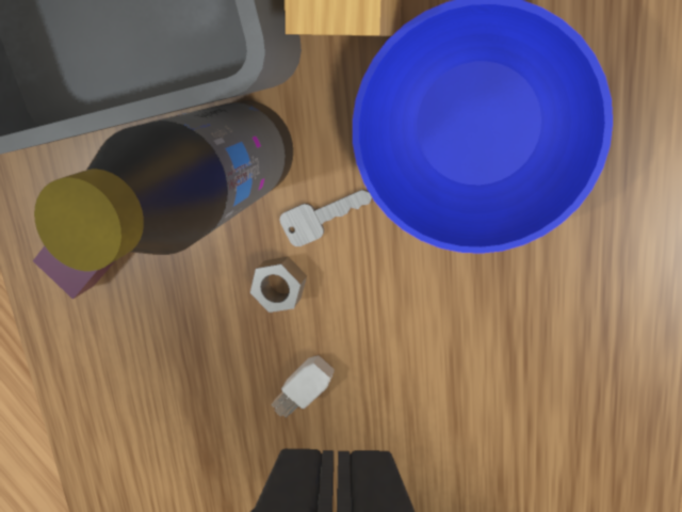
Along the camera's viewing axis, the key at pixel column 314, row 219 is 13 inches out.
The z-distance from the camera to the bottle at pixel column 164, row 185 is 8 inches.
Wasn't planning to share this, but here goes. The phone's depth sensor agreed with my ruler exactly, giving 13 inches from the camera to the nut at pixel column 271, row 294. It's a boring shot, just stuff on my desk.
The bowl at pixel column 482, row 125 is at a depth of 11 inches.
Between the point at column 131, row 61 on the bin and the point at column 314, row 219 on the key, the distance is 5 inches.
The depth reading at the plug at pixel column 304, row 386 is 13 inches.
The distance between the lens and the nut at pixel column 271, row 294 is 13 inches.
